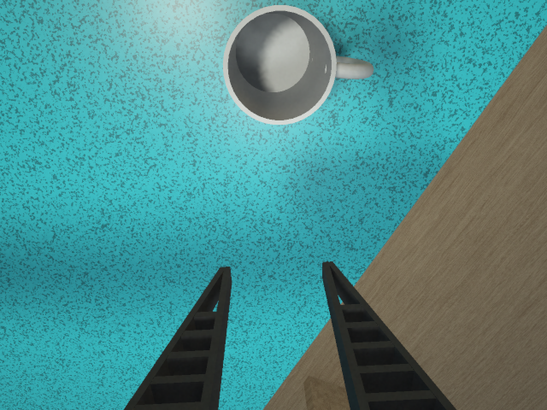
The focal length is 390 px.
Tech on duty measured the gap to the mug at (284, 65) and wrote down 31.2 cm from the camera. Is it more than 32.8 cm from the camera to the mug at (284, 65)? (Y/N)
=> N
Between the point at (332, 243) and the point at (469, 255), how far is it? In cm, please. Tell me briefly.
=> 112.2 cm
